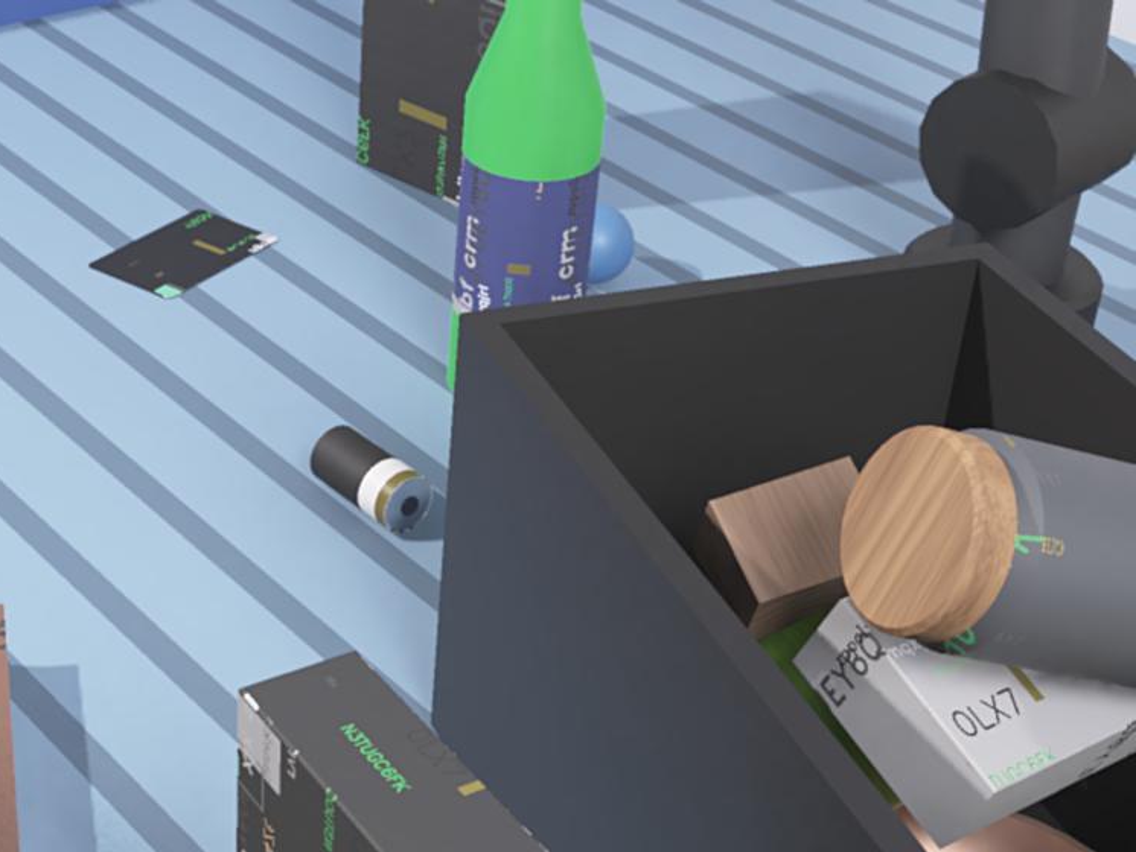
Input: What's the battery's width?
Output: ~0.025 m
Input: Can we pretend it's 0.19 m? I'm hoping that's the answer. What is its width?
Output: ~0.025 m
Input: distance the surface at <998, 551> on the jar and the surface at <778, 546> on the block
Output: ~0.108 m
